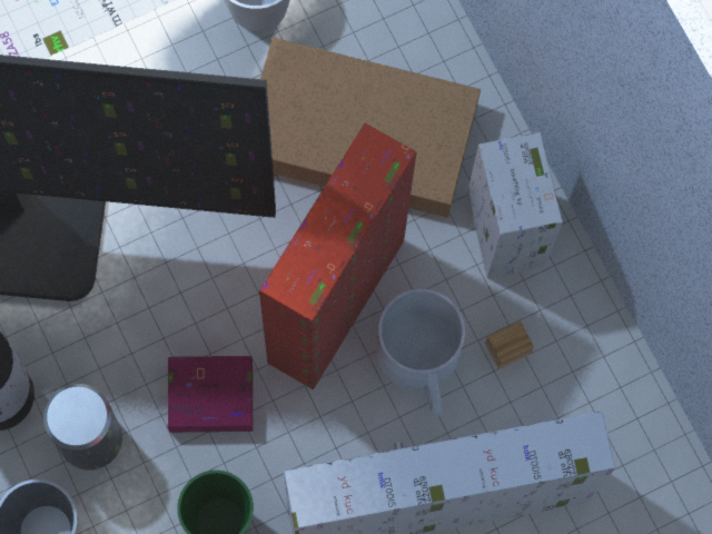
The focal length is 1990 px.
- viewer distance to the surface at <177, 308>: 2.09 m
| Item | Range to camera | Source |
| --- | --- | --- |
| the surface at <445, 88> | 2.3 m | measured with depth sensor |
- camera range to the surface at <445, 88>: 2.3 m
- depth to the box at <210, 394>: 2.22 m
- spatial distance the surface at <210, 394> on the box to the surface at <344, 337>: 0.17 m
